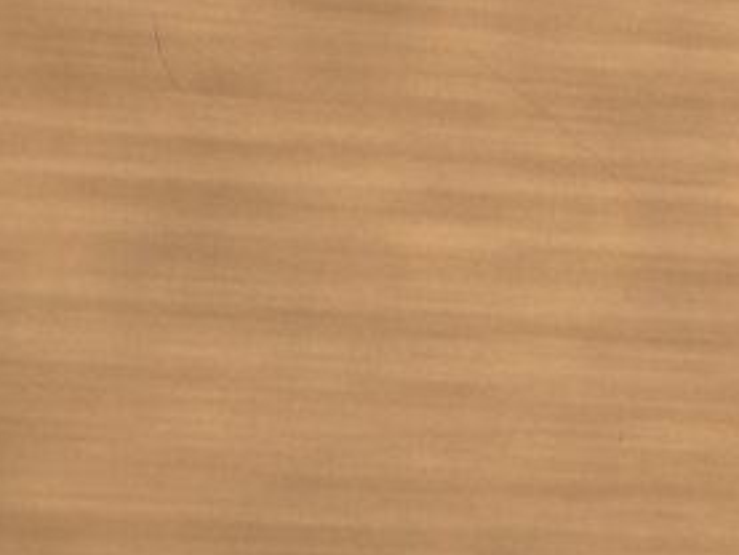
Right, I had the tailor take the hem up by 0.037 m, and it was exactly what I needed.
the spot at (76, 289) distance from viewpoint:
0.157 m
